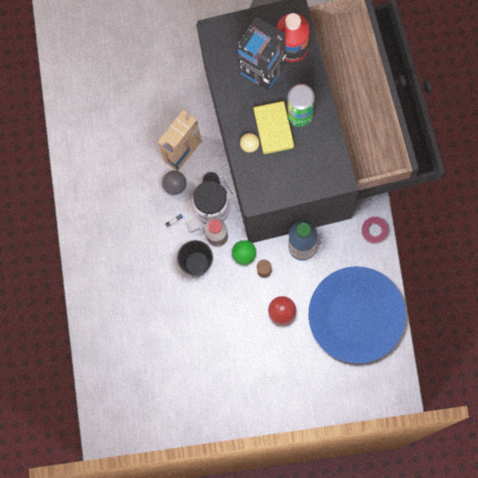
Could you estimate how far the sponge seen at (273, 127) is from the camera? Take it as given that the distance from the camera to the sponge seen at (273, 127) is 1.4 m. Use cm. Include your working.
Depth = 140.0 cm (given)
So the depth is 140.0 cm.
